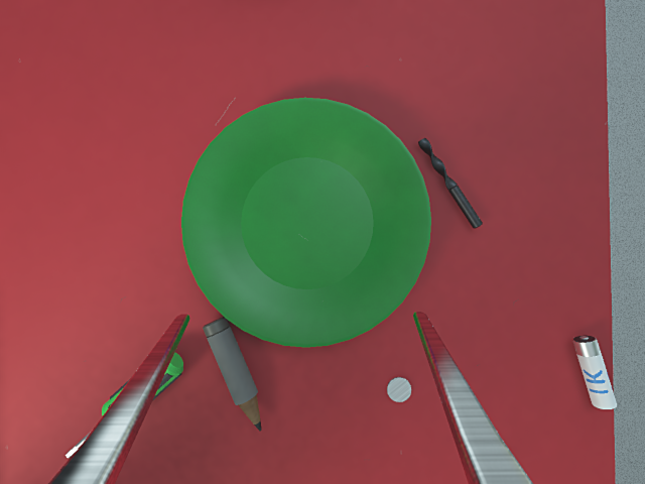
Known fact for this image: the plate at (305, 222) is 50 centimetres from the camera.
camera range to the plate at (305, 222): 50 centimetres
